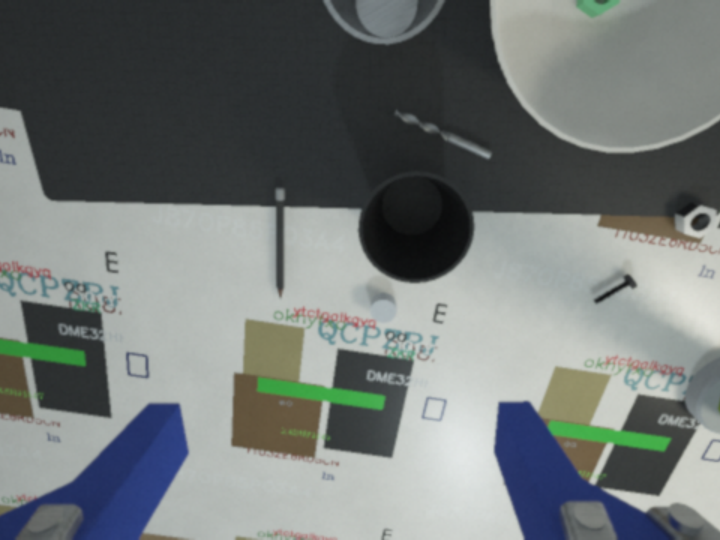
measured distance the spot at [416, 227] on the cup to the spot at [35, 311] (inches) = 15
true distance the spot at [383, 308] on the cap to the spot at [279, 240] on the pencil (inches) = 4
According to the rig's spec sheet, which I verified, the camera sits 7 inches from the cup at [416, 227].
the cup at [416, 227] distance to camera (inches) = 7
